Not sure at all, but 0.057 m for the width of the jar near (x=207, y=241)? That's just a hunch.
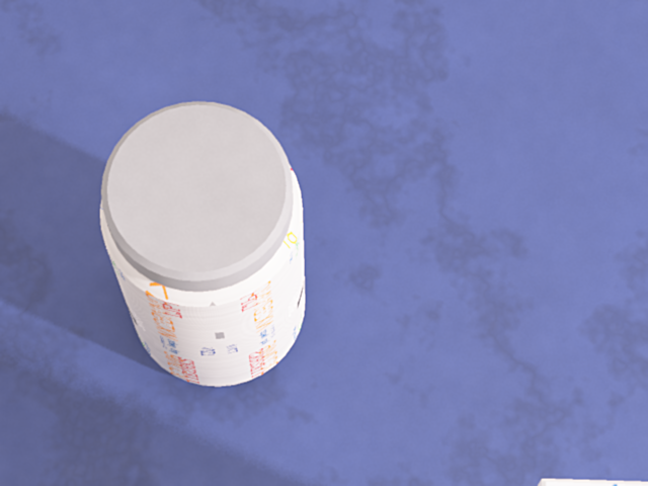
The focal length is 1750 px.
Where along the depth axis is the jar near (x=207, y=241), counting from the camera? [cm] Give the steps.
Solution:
Actual size ≈ 6.0 cm
Edges: (106, 246), (301, 240)
Size in pixels = sqrt((301 - 106)^2 + (246 - 240)^2) = 195 px
Depth = focal length * actual size / size in pixels = 1750 * 6.0 / 195 = 53.8 cm
